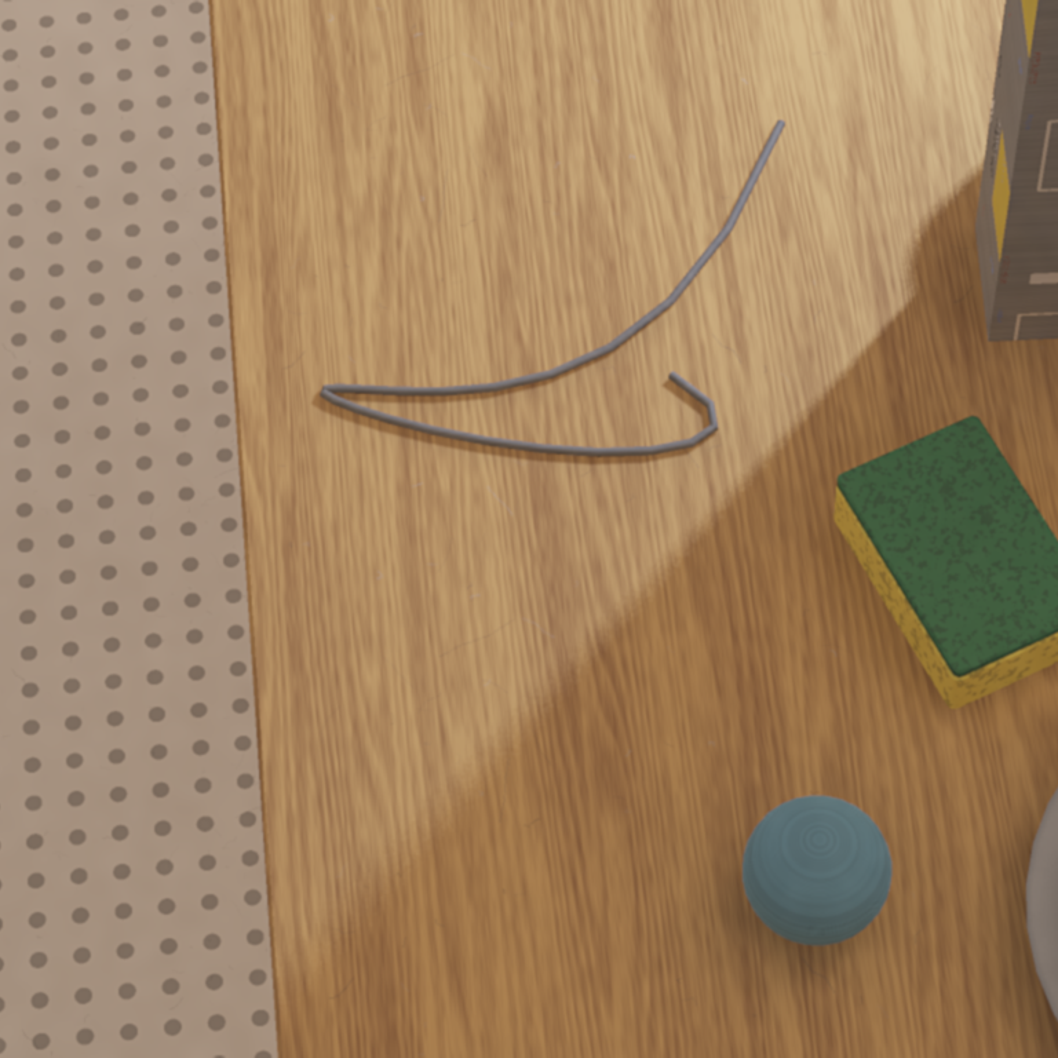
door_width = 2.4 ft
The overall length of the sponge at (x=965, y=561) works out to 0.3 ft.
